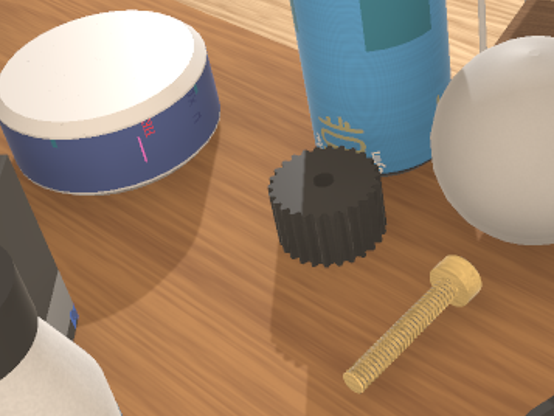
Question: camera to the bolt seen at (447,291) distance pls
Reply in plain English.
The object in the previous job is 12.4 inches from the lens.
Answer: I'd say 12.4 inches.

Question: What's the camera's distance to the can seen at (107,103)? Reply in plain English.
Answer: Estimated at 15 inches.

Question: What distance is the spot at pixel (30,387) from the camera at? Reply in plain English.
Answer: About 7.5 inches from the camera.

